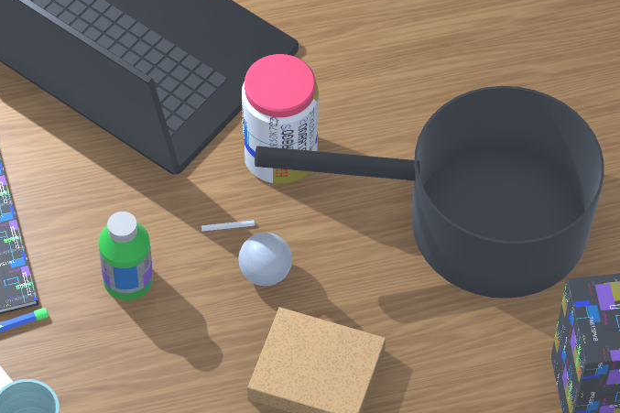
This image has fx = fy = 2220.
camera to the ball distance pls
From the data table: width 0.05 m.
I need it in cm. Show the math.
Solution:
Real size = 5.0 cm (as stated)
Edges: (239, 259), (291, 259)
Size in the image = 291 - 239 = 52 px
Distance from the camera = focal length × real size / size in the image = 2220 × 5.0 / 52 = 213.5 cm
